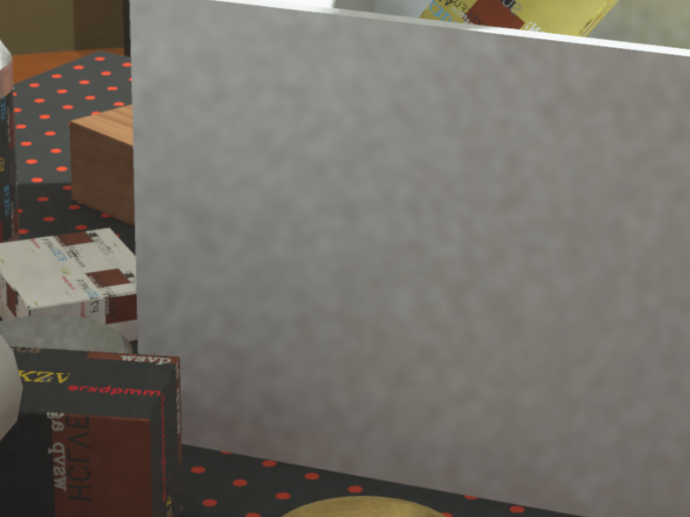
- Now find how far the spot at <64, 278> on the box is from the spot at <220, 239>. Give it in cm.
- The distance from the spot at <64, 278> on the box to the spot at <220, 239> is 18.8 cm.
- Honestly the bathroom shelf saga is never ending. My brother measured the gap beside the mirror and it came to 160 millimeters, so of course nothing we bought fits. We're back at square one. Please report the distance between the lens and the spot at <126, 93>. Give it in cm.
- The range from the camera to the spot at <126, 93> is 169.9 cm.
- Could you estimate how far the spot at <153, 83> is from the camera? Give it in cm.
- The distance between the lens and the spot at <153, 83> is 114.7 cm.
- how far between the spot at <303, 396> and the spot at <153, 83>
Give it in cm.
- From the spot at <303, 396> to the spot at <153, 83> it is 16 cm.
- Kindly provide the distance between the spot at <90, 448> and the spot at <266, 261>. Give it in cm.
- Going straight from the spot at <90, 448> to the spot at <266, 261> covers 13.9 cm.
